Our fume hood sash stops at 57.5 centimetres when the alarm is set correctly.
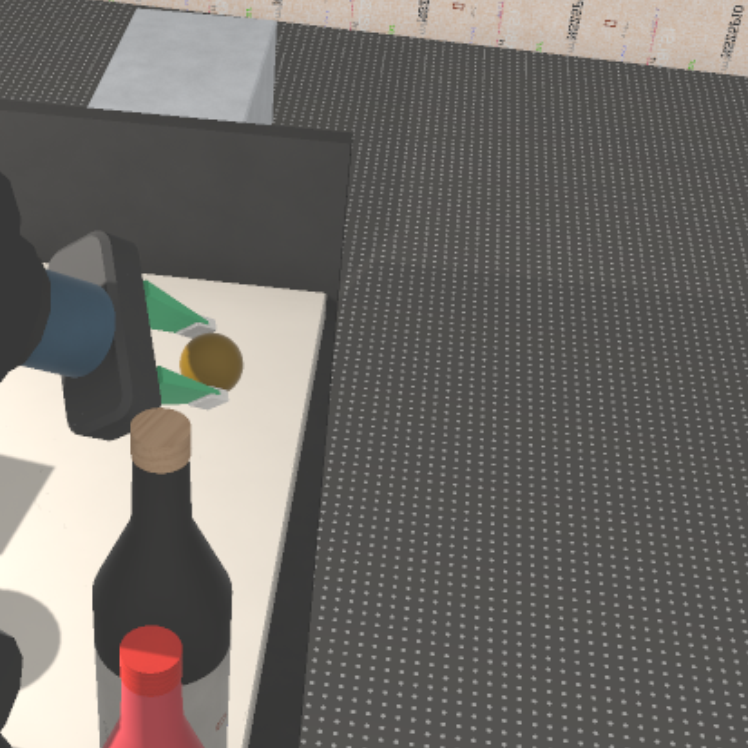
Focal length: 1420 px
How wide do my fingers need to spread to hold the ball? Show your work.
Distance ≈ 93.7 cm
Endpoints: (184, 351), (241, 367)
Size in the image = √((241 - 184)² + (367 - 351)²) = 59 px
Actual size = distance × size in the image / focal length = 93.7 × 59 / 1420 = 3.9 cm
